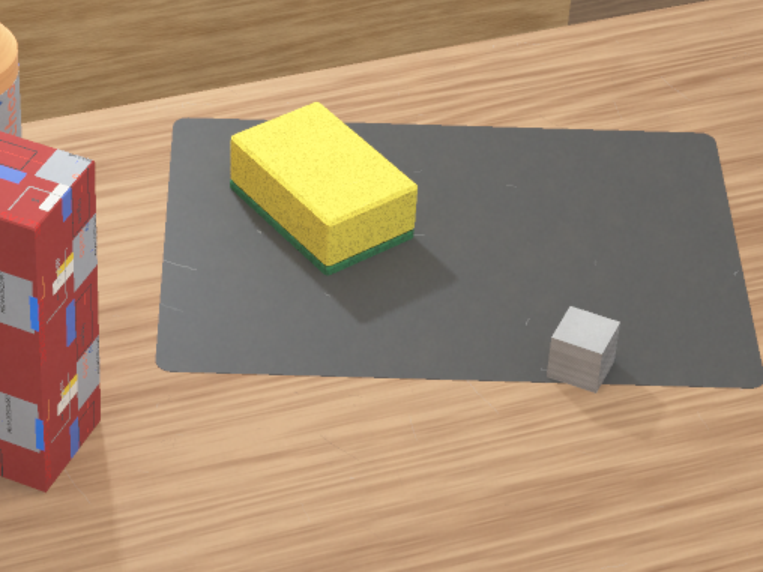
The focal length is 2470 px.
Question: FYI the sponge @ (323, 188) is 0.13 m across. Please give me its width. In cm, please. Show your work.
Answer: Physical span ≈ 13.0 cm (given)
No estimate is needed, so the answer is 13.0 cm.
